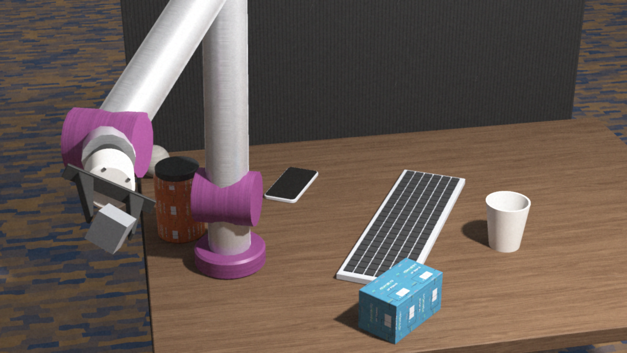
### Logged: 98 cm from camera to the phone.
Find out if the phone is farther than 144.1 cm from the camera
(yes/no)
No.

